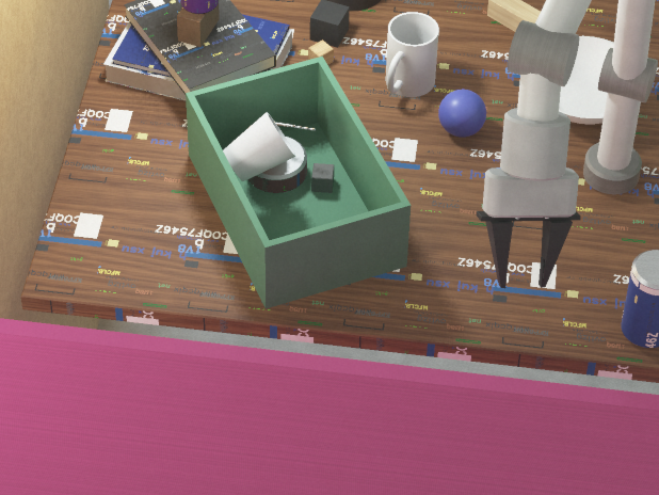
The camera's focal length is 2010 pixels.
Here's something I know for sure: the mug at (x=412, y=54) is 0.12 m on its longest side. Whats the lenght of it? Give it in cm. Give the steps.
Physical size ≈ 12.0 cm (as stated)
Answer: 12.0 cm
